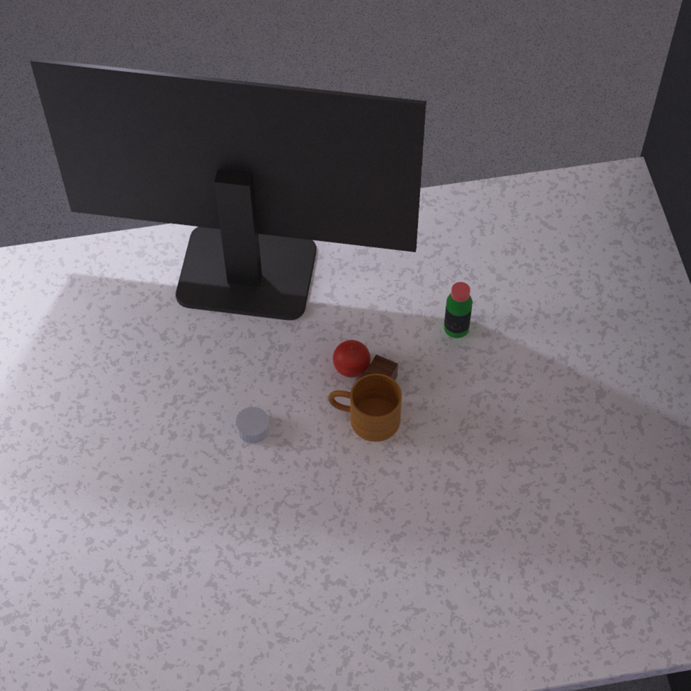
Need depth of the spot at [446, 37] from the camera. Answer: Maybe 3.84 metres.
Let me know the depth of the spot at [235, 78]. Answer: The depth is 3.76 metres.
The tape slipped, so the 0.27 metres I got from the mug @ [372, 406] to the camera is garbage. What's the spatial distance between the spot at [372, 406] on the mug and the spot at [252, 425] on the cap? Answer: Estimated: 0.2 metres.
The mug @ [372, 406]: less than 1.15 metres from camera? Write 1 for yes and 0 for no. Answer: 0
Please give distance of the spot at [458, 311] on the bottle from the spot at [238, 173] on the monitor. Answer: ~0.42 metres
